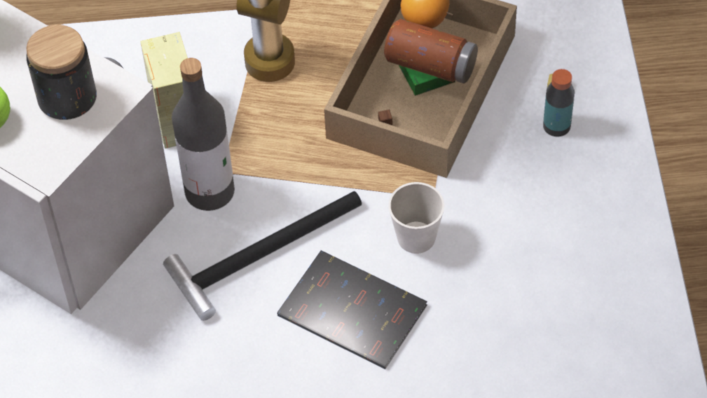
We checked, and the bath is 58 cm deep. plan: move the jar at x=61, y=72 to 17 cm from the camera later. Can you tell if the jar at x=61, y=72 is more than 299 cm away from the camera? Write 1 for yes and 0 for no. 0
